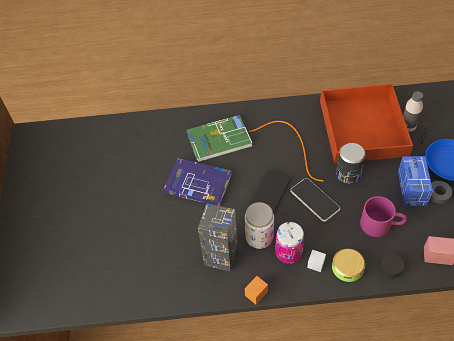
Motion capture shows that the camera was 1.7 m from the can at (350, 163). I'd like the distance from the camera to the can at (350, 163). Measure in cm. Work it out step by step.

Depth ≈ 170.0 cm (from the question)
Answer: 170.0 cm
